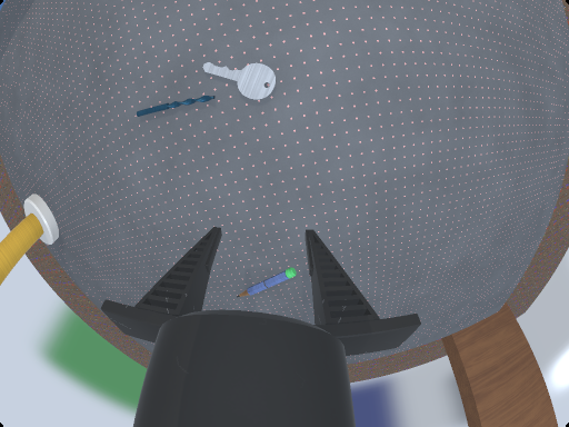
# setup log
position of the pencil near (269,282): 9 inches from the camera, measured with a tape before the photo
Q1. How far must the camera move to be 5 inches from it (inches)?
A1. 4 inches

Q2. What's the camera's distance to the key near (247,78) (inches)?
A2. 5.1 inches

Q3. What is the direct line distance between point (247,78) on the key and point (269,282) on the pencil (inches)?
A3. 7.7 inches

